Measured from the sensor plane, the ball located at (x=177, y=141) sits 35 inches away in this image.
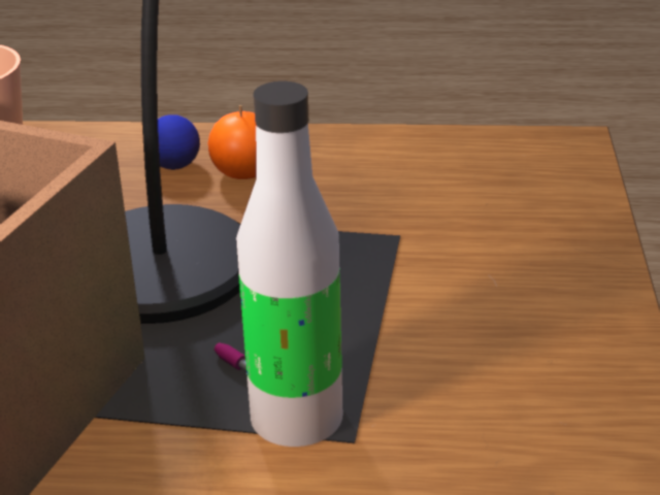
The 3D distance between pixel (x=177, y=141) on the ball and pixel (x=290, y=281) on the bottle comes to 12.9 inches.
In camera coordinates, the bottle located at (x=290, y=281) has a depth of 23.2 inches.
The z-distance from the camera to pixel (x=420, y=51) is 101.7 inches.
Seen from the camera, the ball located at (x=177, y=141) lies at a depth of 35 inches.
